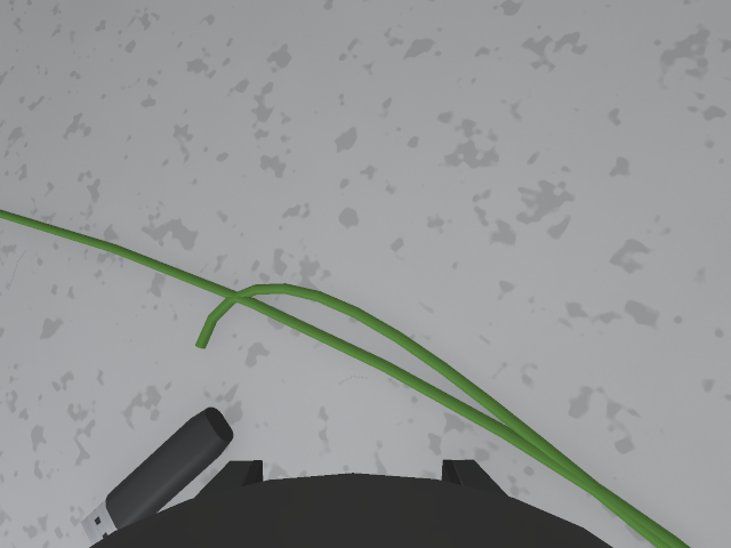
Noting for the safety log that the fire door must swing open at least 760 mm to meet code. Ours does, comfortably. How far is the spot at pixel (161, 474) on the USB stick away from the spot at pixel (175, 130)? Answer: About 116 mm.
